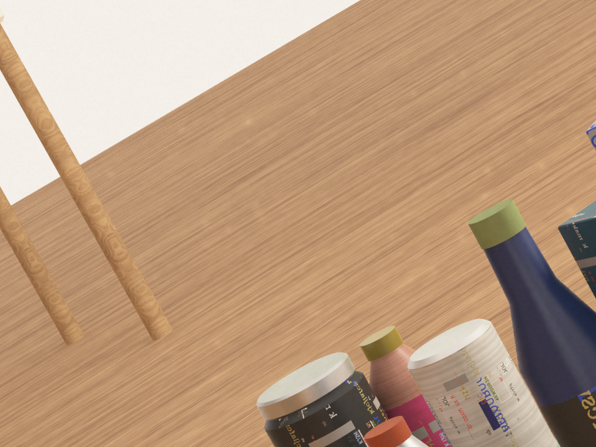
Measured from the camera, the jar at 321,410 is 2 m away.
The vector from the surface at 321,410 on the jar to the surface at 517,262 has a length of 0.4 m.
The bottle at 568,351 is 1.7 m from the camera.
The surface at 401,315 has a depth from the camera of 2.9 m.
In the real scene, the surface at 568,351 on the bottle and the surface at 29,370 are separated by 2.3 m, point to point.
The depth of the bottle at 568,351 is 1.7 m.
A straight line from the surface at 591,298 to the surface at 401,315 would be 0.4 m long.
